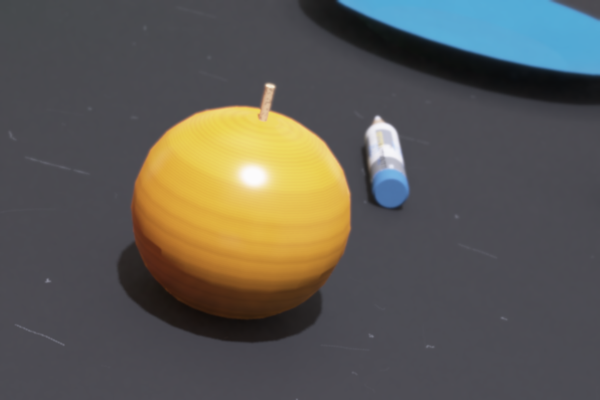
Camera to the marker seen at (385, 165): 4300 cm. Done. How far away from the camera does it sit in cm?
Roughly 41.8 cm. The 4300 cm figure must have the wrong number or unit.
